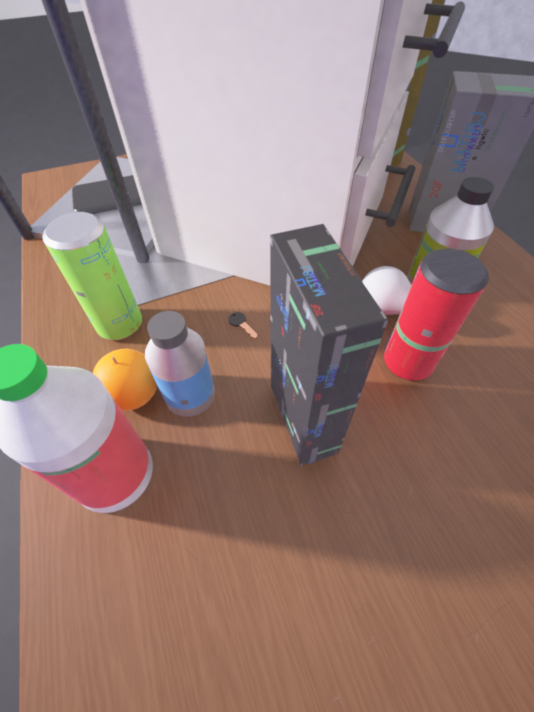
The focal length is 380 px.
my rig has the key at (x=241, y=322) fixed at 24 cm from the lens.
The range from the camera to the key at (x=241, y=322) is 24 cm.
